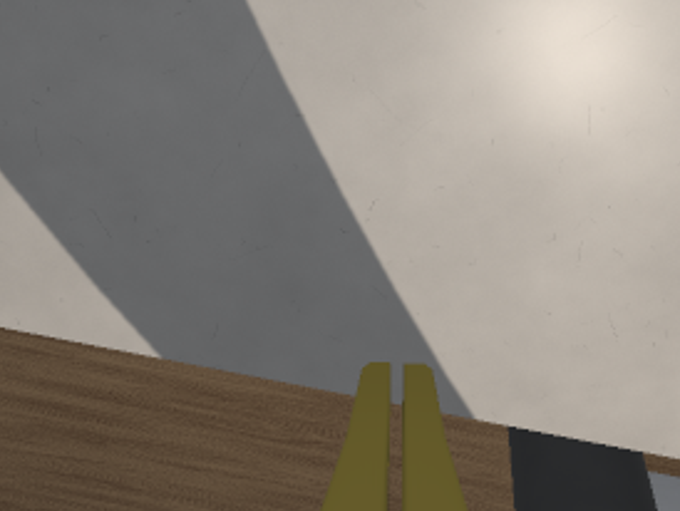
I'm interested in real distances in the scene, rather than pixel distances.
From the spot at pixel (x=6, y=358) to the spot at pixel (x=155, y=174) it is 147.6 cm.
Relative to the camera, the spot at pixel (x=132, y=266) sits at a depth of 37.2 cm.
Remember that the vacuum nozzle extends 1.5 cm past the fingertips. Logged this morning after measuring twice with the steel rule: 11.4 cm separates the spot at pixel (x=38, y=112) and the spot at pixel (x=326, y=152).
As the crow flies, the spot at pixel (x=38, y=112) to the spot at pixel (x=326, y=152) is 11.4 cm.
